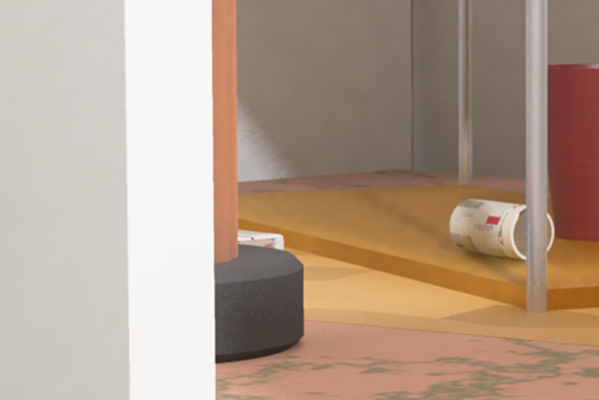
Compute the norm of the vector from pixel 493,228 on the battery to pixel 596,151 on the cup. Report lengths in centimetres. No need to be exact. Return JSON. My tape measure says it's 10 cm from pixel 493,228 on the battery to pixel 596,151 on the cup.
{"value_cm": 10}
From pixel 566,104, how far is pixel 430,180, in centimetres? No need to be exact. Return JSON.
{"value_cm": 53}
